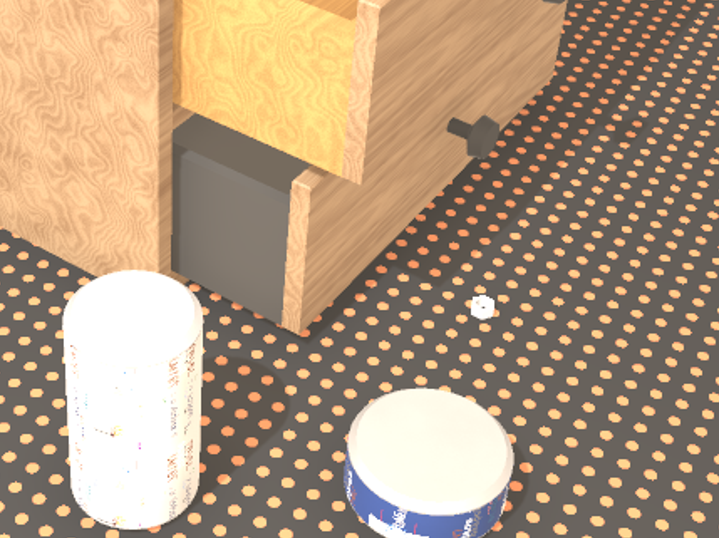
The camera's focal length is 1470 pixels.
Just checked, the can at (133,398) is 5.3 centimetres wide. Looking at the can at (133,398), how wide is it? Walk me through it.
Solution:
Physical size = 5.3 cm, as given
No estimate is needed, so the answer is 5.3 cm.
